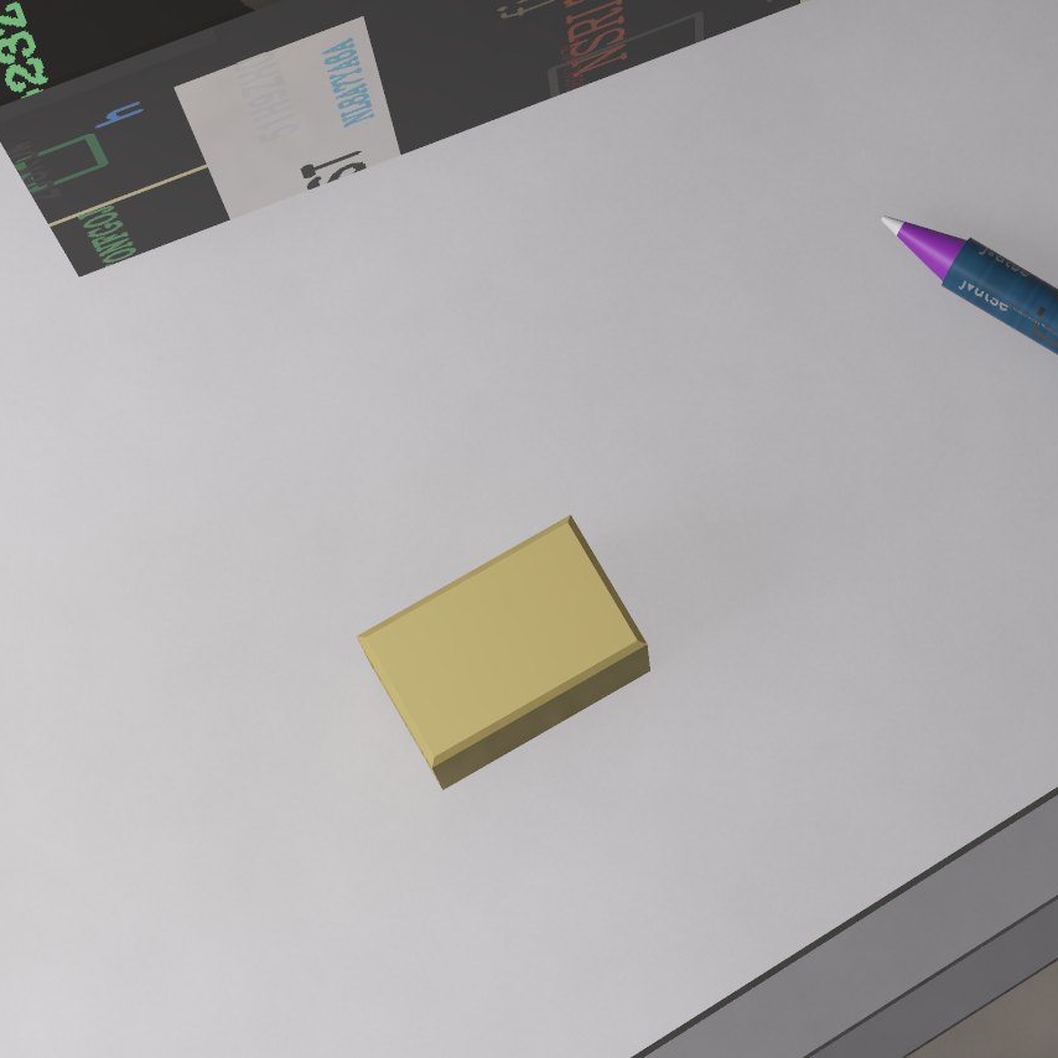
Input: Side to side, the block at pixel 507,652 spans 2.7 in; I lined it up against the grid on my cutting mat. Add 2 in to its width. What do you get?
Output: 4.7 in.
